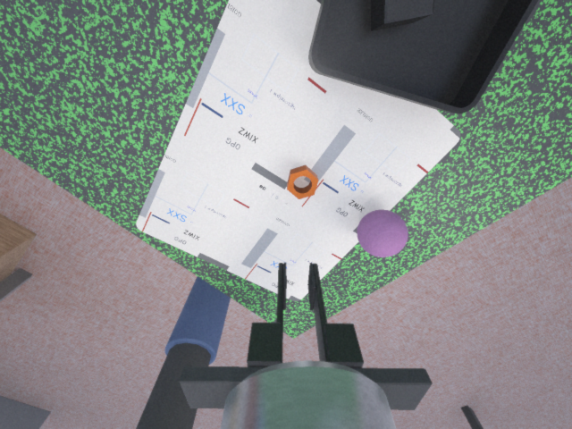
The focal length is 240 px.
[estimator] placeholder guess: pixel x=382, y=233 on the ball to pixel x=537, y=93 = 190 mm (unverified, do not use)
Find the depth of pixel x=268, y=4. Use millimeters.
Looks like 204 mm.
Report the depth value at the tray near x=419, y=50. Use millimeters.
The tray near x=419, y=50 sits about 218 mm away.
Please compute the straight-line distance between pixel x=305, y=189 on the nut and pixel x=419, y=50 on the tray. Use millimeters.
My estimate is 169 mm.
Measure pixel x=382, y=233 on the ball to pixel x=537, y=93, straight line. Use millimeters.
It's about 208 mm.
